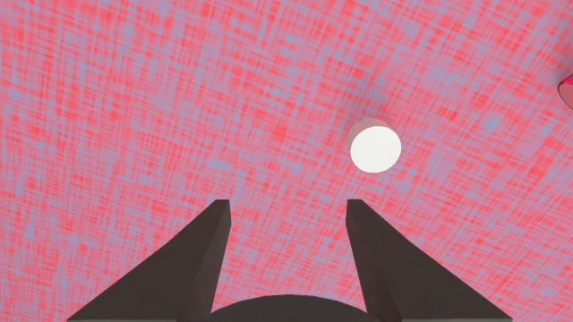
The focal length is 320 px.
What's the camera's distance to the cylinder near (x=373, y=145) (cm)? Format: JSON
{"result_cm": 21.7}

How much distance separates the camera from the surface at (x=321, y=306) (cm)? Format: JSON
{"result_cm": 7.2}

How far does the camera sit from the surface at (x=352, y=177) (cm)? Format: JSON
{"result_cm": 24.9}

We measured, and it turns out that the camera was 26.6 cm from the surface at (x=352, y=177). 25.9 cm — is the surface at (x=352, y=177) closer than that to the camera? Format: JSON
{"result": false}

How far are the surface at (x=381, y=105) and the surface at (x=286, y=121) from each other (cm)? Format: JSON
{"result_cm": 7.3}

